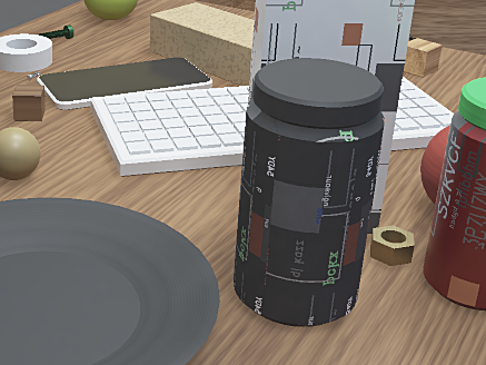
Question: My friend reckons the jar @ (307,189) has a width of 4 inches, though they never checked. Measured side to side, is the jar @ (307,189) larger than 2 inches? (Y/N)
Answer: Y.

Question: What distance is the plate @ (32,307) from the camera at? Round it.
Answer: 20 inches.

